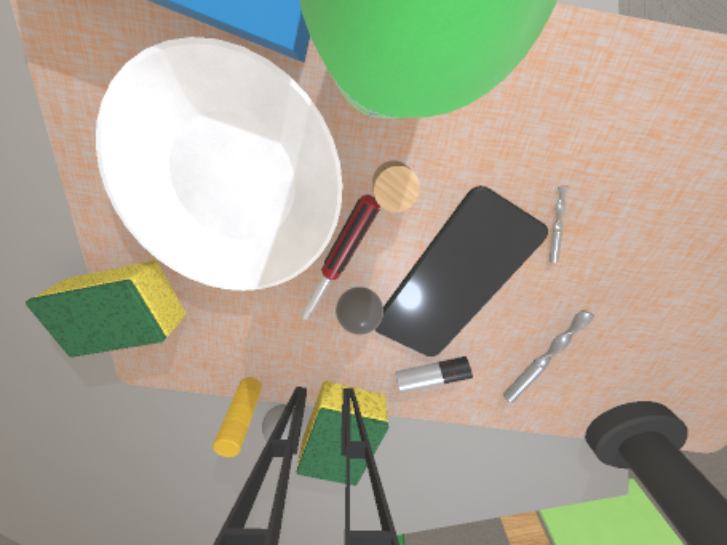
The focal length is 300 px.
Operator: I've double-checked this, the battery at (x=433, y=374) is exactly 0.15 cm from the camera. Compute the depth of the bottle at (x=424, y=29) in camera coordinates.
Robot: about 5.6 cm
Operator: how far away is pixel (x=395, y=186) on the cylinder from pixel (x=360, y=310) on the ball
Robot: about 9.5 cm
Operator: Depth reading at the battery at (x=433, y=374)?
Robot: About 28.9 cm, going by the photo. Is 0.15 cm a typo?
